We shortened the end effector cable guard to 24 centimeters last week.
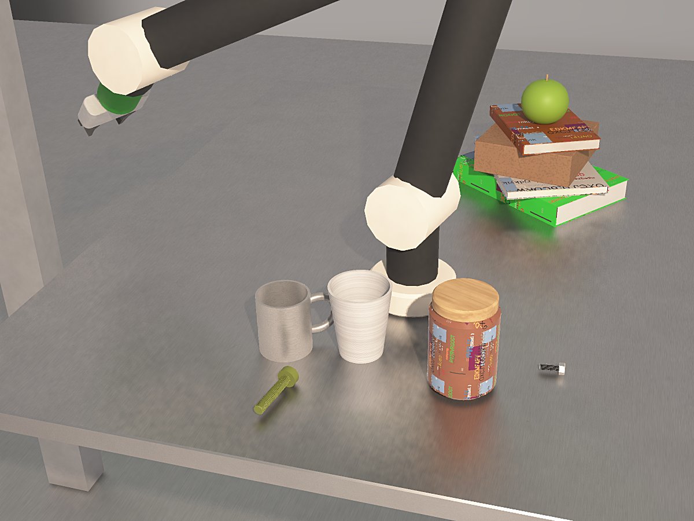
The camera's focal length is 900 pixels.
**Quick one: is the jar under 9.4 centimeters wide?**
Yes.

